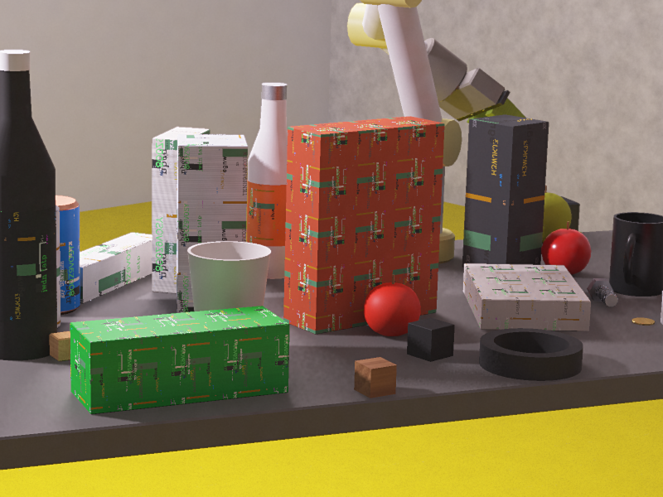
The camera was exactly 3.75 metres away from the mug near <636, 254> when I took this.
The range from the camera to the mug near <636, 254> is 3.75 metres.
